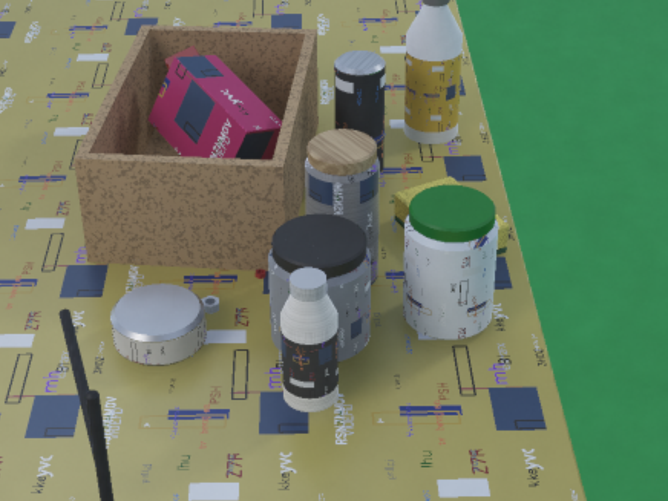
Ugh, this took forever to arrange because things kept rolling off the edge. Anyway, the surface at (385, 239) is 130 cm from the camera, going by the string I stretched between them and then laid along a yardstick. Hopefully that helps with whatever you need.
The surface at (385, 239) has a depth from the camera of 130 cm.
